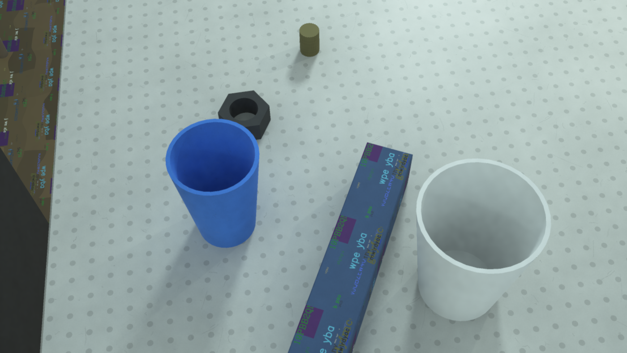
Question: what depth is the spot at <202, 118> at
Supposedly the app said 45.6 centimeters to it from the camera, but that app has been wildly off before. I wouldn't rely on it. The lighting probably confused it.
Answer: Approximately 63.7 centimeters

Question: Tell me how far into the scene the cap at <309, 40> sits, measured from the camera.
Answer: Approximately 65.7 centimeters

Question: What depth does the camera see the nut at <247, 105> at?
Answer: Approximately 63.2 centimeters

